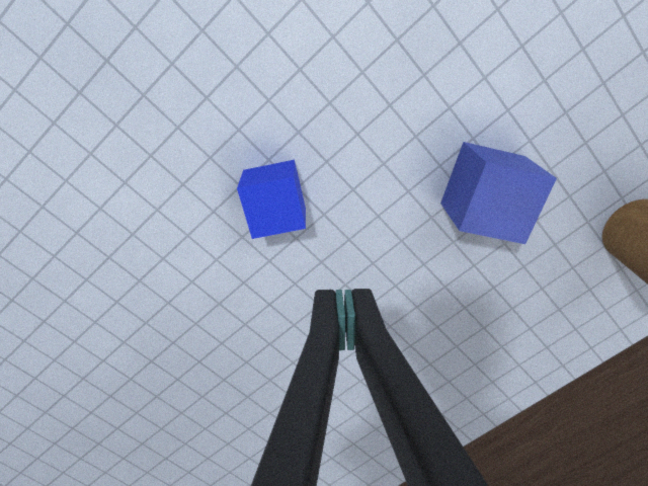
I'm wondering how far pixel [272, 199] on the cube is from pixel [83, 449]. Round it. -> 0.29 m.
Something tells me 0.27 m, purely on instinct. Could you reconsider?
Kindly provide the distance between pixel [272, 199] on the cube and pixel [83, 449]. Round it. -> 0.29 m.
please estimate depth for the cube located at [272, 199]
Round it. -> 0.27 m.
